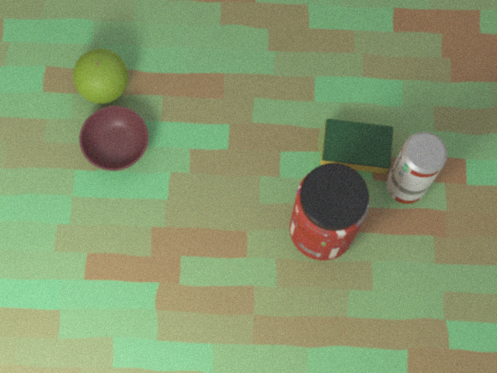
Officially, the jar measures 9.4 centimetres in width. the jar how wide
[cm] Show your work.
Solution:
Real span ≈ 9.4 cm (from the question)
No estimate is needed, so the answer is 9.4 cm.
